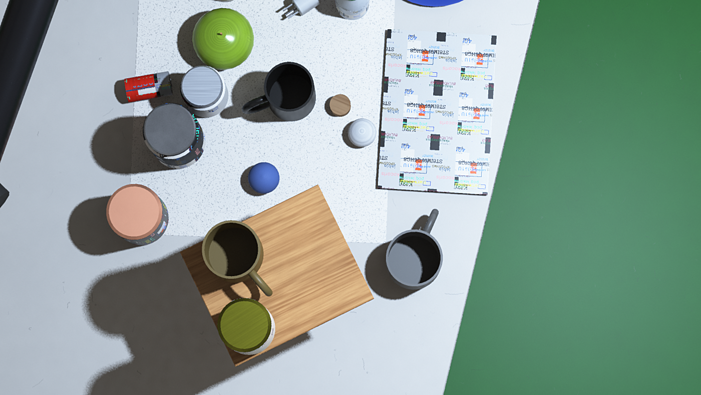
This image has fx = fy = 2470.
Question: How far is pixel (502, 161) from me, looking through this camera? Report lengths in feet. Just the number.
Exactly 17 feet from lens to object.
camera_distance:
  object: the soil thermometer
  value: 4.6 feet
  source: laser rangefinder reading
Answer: 17

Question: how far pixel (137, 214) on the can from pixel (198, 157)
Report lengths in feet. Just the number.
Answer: 0.6

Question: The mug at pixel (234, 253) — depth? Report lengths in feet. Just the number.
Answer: 12.8

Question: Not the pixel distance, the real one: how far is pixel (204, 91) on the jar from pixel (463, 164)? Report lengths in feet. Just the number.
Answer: 1.5

